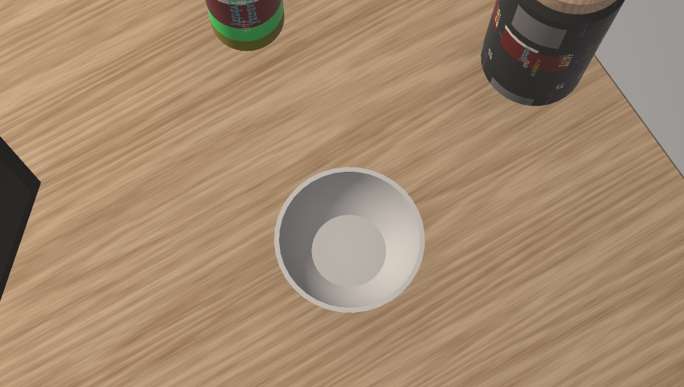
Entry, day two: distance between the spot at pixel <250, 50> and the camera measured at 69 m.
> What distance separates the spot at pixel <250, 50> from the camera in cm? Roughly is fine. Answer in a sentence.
About 69 cm, going by the photo. Is 69 m a typo?
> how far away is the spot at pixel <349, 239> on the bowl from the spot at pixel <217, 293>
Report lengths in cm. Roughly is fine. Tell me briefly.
Roughly 9 cm.
